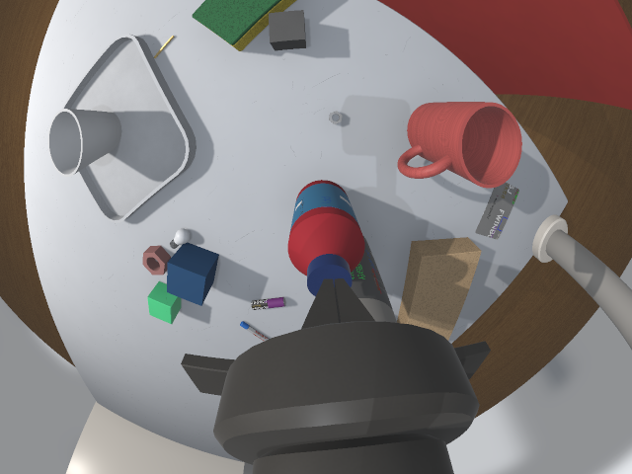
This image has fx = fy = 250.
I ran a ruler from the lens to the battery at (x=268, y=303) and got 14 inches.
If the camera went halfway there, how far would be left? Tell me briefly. It works out to 7 inches.
